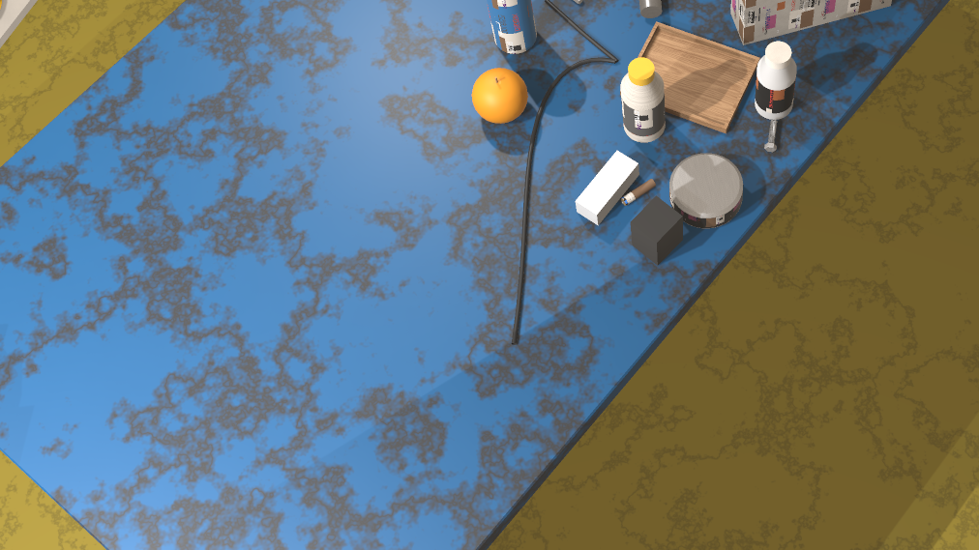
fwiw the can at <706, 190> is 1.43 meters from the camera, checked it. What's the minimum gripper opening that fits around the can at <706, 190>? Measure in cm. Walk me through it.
Distance from the camera = 143.0 cm (your figure)
Edges: (669, 190), (742, 190)
Apparent size = 742 - 669 = 73 px
Focal length: about 1510 px
Actual size = distance from the camera * apparent size / focal length = 143.0 * 73 / 1510 = 6.9 cm
